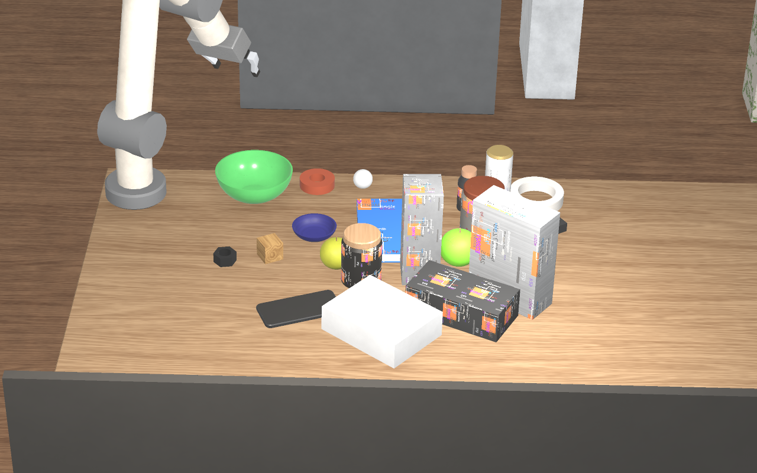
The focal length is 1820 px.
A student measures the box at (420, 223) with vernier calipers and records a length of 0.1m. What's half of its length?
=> It works out to 0.05m.
